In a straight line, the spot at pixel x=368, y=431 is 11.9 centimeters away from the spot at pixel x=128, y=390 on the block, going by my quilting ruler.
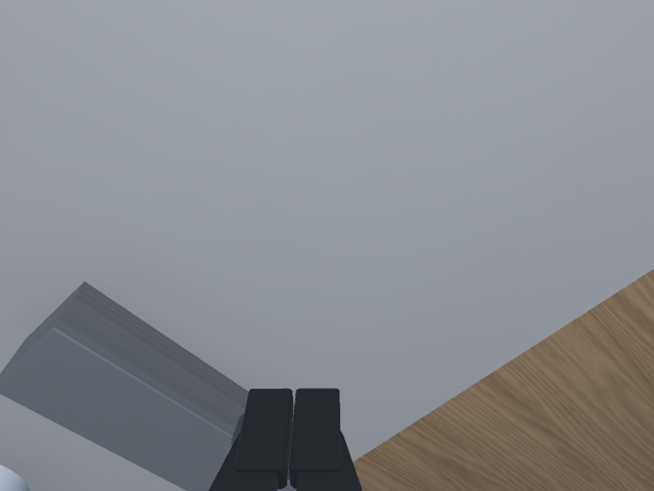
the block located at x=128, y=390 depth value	17.8 centimeters
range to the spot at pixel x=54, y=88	14.7 centimeters
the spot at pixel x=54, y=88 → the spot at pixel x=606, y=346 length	140.3 centimeters
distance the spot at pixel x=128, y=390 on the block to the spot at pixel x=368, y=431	11.9 centimeters
